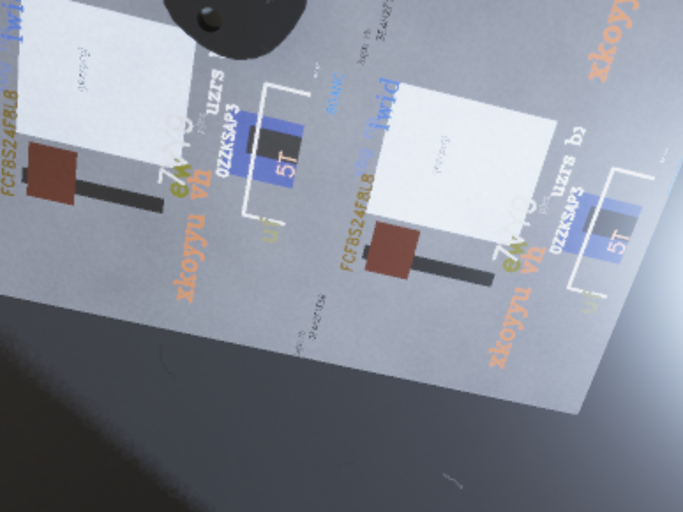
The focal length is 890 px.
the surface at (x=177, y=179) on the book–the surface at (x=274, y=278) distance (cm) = 2.6
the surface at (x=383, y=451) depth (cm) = 22.9
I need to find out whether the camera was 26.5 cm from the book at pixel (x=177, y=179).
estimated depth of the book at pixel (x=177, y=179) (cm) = 16.5
